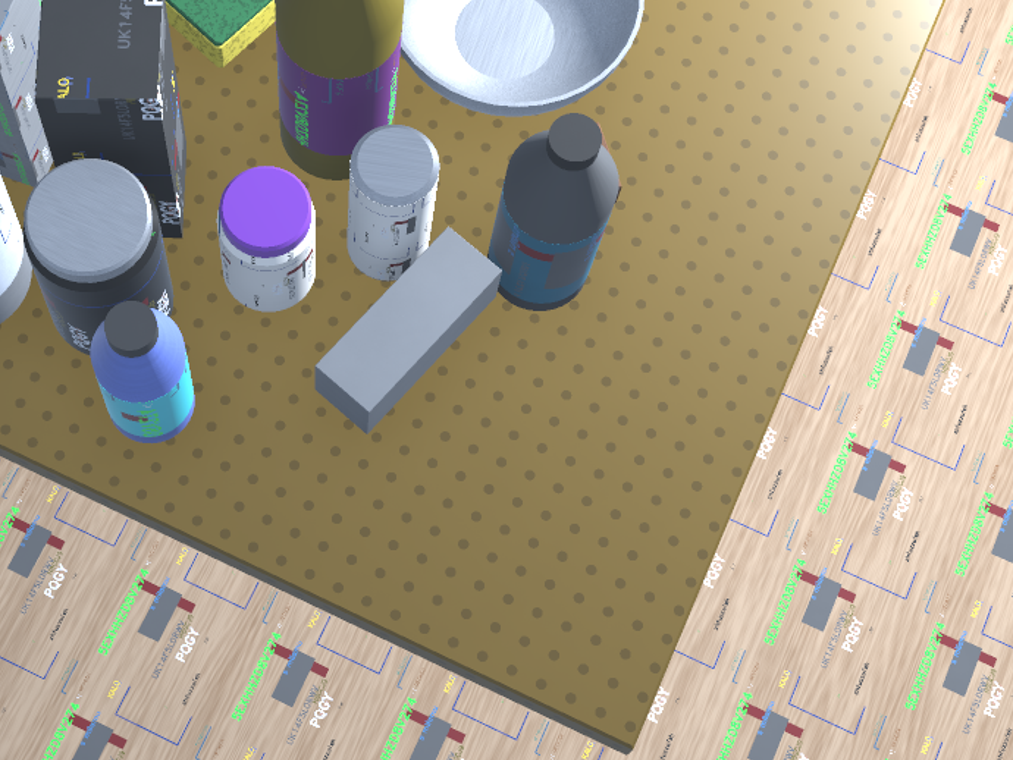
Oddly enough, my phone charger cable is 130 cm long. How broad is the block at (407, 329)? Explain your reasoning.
Distance ~ 120.8 cm
Opposite edges: (377, 301), (437, 357)
Size in pixels = sqrt((437 - 377)**2 + (357 - 301)**2) = 82 px
Focal length ~ 1940 px
True size = distance * size in pixels / focal length = 120.8 * 82 / 1940 = 5.1 cm
